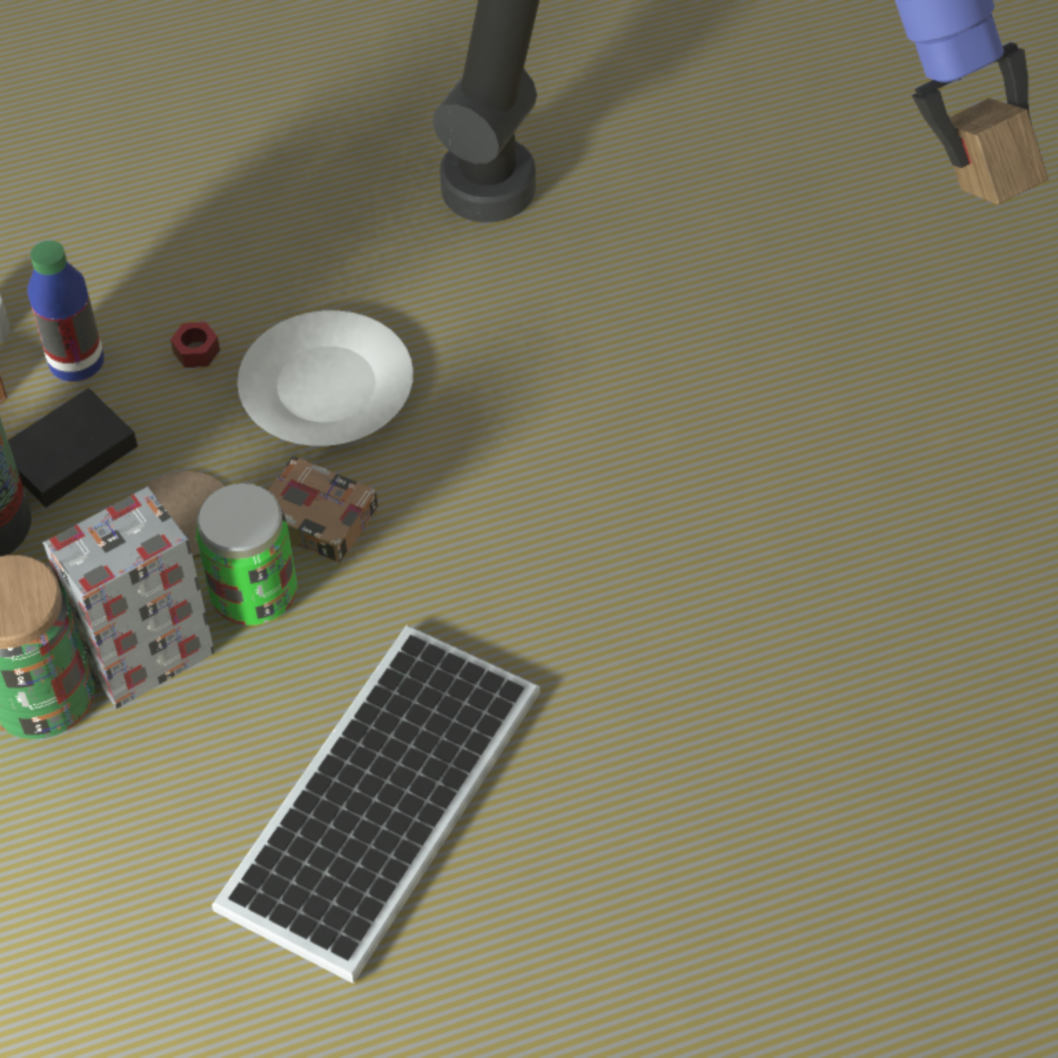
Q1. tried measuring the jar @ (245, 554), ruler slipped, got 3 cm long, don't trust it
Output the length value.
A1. 13 cm

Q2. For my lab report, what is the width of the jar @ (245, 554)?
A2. 7 cm

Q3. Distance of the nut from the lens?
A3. 214 cm

